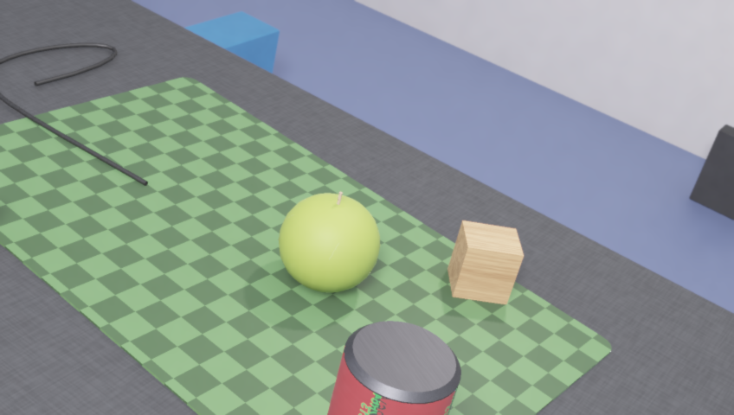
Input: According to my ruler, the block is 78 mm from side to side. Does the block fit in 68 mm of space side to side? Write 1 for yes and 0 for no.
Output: 0
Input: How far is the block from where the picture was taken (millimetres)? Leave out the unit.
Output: 1111
